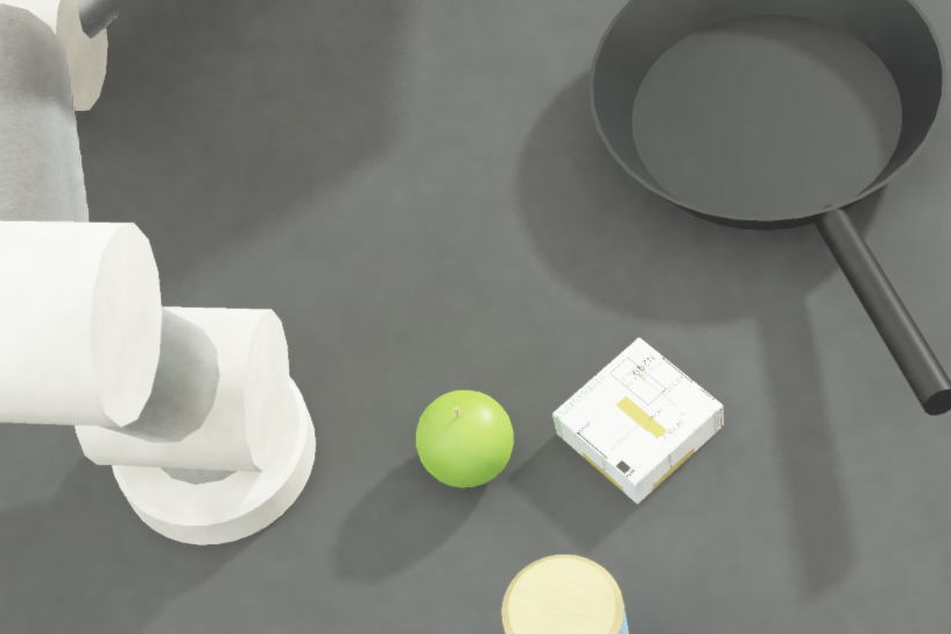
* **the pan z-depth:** 133.3 cm.
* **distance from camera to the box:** 118.9 cm.
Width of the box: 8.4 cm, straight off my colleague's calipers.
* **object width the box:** 8.4 cm.
